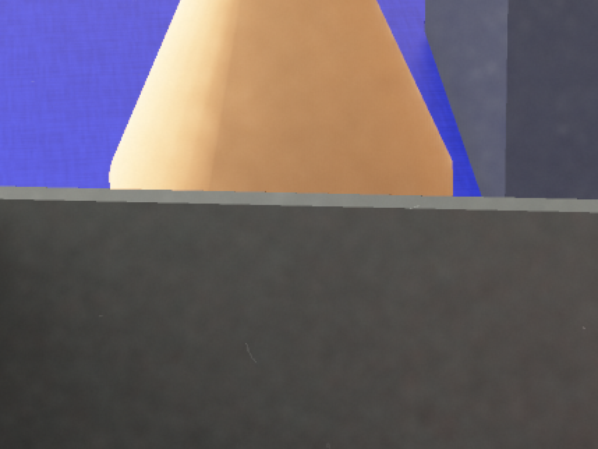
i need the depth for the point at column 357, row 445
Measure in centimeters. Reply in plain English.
It's roughly 58.2 cm from the lens.
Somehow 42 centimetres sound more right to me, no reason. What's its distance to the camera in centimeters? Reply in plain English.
Looks like 58.2 cm.
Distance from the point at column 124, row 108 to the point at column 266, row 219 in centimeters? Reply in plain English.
Somewhere around 225.1 cm.
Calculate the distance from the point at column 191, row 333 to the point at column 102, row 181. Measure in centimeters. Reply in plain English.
My estimate is 208.7 cm.
